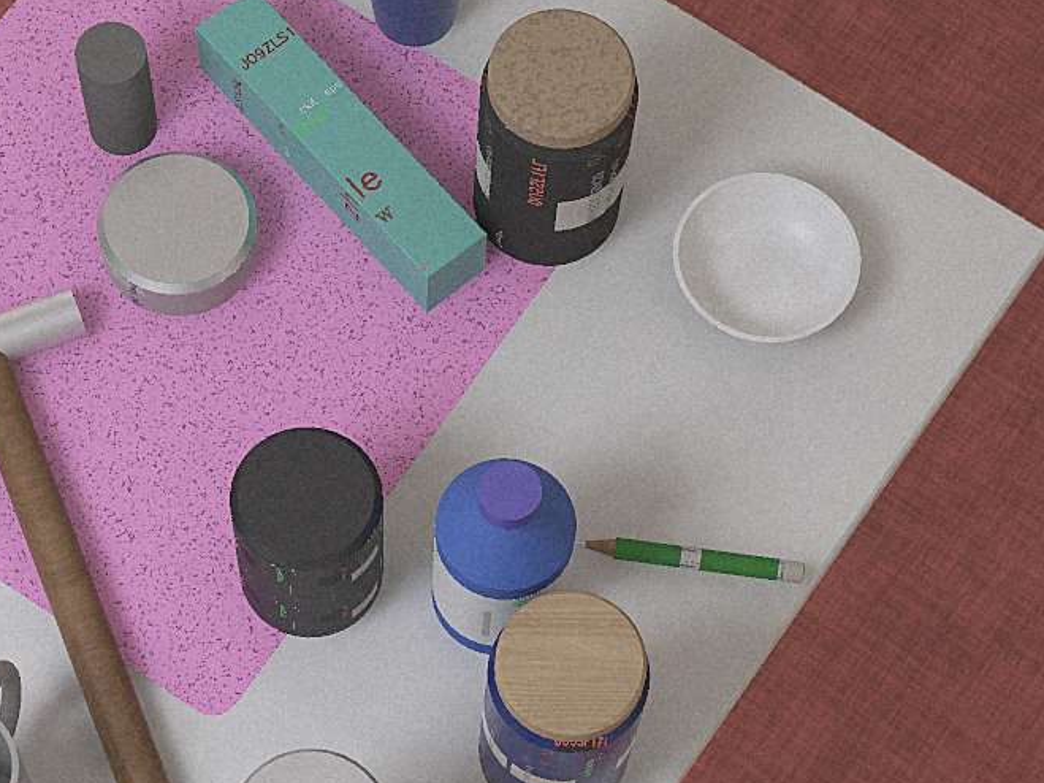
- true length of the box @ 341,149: 0.7 feet
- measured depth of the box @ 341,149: 4.8 feet
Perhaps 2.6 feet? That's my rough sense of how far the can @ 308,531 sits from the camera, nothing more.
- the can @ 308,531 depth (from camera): 4.3 feet
